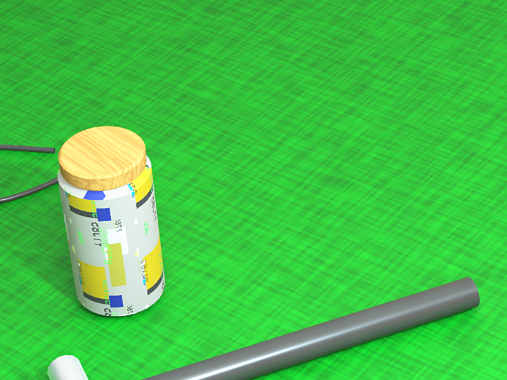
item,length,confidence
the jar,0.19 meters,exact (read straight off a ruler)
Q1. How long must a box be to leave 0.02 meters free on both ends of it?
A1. 0.23 meters.

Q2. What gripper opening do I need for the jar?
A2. 0.09 meters.

